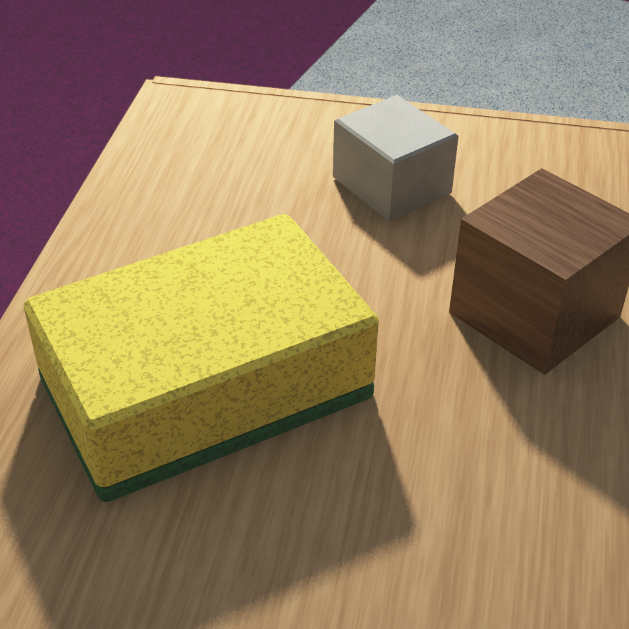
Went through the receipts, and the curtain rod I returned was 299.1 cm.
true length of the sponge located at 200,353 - 10.1 cm.
